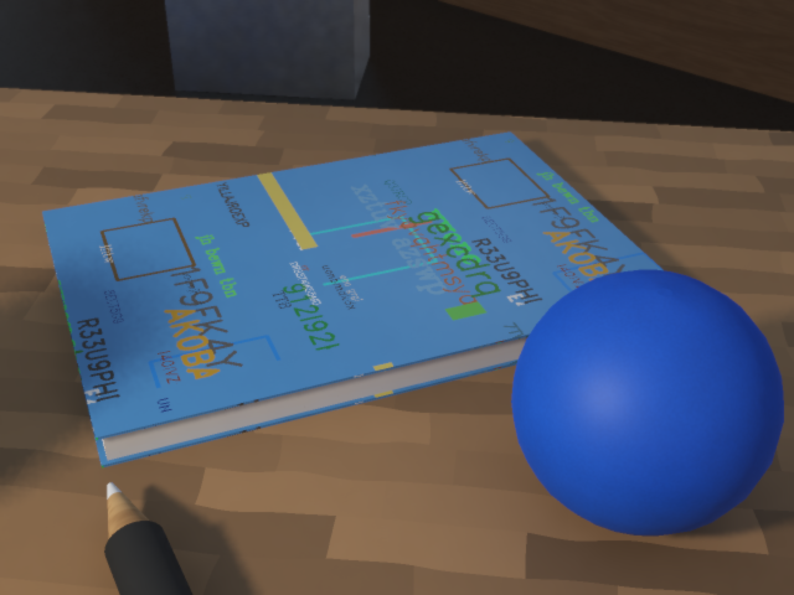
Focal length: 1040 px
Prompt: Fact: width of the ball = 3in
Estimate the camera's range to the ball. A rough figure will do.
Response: 11in

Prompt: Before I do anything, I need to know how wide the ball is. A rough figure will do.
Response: 3in

